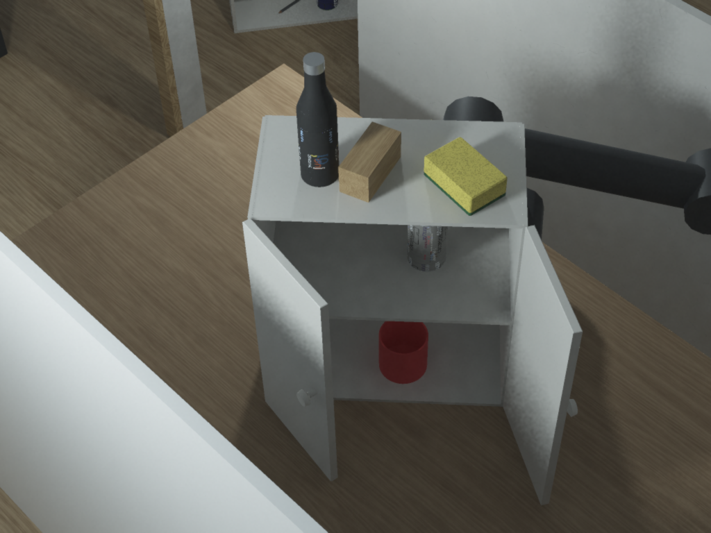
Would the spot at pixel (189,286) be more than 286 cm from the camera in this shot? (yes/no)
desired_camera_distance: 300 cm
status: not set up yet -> no
